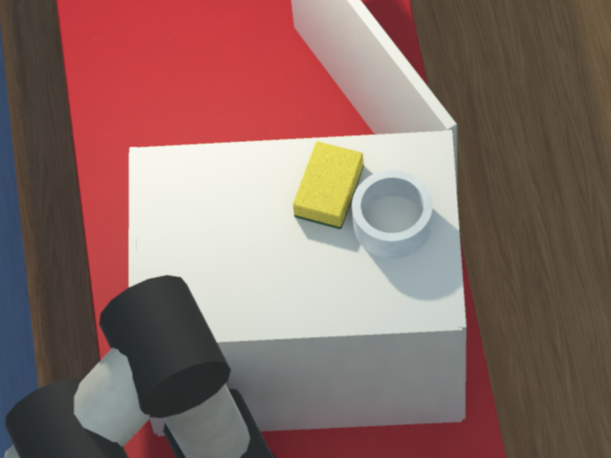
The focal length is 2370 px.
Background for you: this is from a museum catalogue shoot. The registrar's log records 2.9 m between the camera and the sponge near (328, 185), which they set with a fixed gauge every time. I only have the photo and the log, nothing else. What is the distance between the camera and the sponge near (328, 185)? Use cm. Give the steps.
Depth ≈ 290.0 cm (given)
No estimate is needed, so the answer is 290.0 cm.
